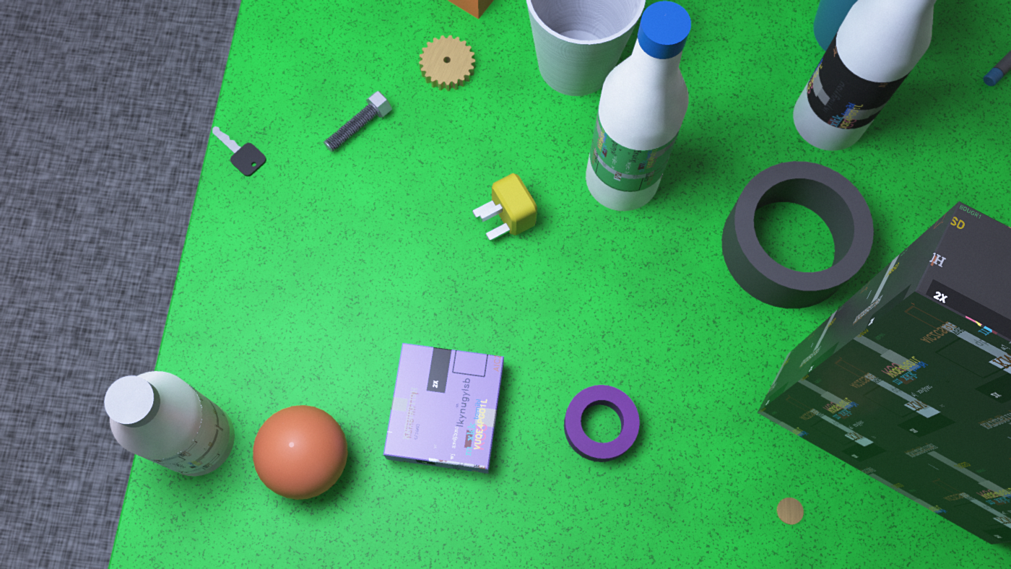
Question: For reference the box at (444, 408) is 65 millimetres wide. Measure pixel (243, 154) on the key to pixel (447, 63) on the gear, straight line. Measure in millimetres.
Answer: 157 millimetres

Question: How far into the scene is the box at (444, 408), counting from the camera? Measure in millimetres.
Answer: 642 millimetres

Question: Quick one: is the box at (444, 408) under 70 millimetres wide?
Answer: Yes

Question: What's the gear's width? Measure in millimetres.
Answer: 39 millimetres

